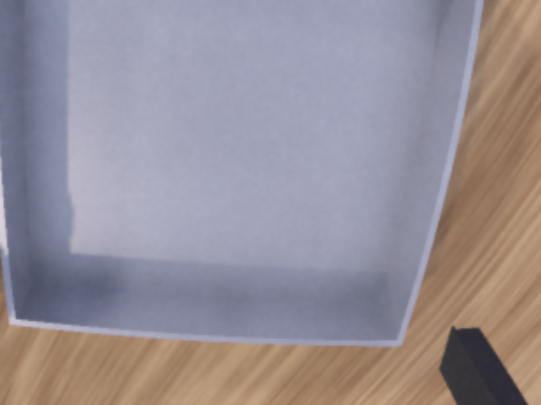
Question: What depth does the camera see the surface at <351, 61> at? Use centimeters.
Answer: 23.3 cm

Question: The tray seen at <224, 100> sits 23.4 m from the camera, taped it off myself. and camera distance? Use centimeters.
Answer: Roughly 23.4 cm. The 23.4 m figure must have the wrong number or unit.

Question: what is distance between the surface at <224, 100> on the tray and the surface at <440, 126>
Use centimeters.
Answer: 9.5 cm

